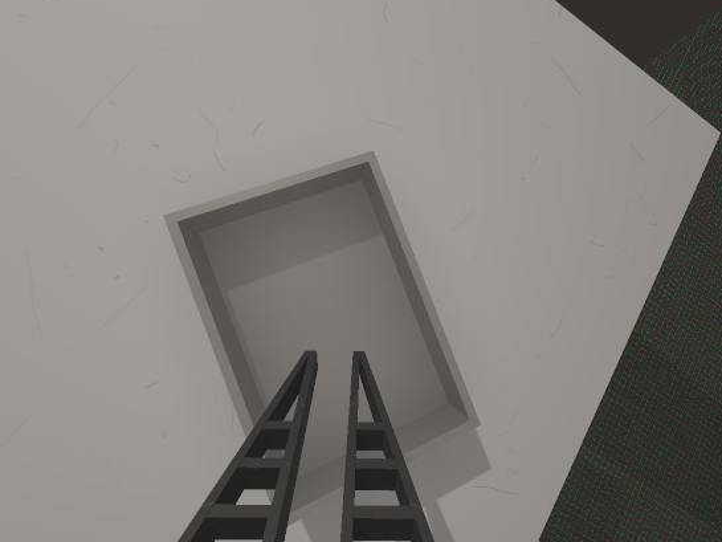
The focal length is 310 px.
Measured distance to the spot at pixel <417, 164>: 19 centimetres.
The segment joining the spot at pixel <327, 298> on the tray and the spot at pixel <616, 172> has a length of 21.9 centimetres.
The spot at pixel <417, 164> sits 19 centimetres from the camera.
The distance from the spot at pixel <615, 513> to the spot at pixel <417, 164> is 129.4 centimetres.
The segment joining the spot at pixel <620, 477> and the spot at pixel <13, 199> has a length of 139.6 centimetres.
